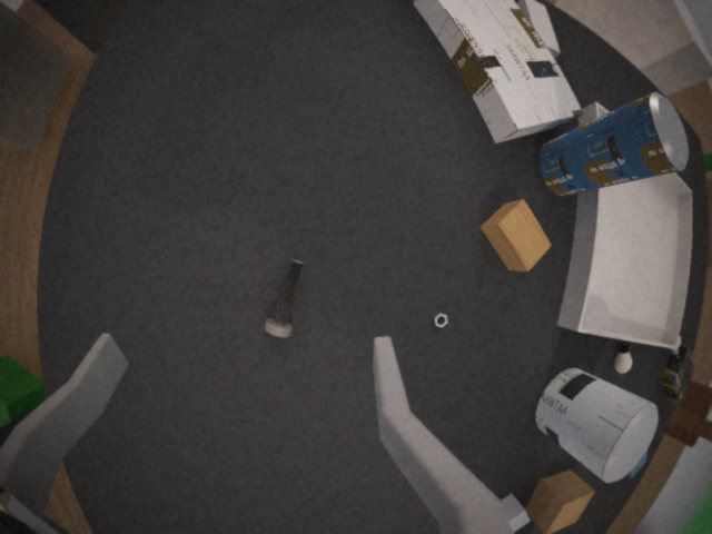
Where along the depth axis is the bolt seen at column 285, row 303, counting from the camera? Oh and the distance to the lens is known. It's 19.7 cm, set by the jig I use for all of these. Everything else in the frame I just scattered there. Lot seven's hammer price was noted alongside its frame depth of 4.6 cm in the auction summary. It's 19.7 cm, as stated.
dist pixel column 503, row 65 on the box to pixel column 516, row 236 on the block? It comes to 14.2 cm.
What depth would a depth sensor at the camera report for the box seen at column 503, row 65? The depth is 18.2 cm.
